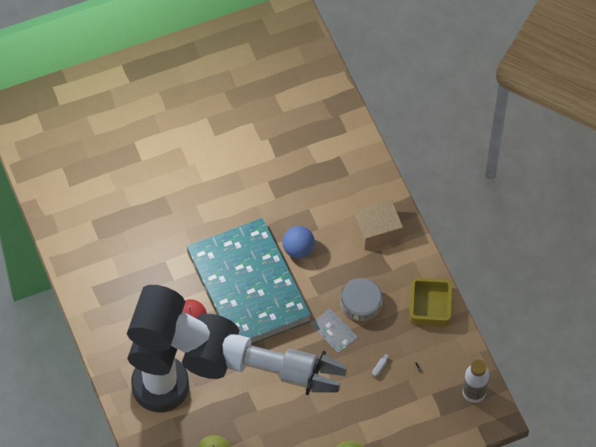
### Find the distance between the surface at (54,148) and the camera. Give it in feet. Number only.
16.3

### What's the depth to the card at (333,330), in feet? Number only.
15.6

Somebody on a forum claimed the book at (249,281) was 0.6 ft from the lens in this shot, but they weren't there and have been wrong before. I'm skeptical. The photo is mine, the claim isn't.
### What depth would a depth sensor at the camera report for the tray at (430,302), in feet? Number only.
15.7

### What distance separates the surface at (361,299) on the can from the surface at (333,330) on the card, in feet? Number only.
0.3

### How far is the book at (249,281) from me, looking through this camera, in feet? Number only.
15.7

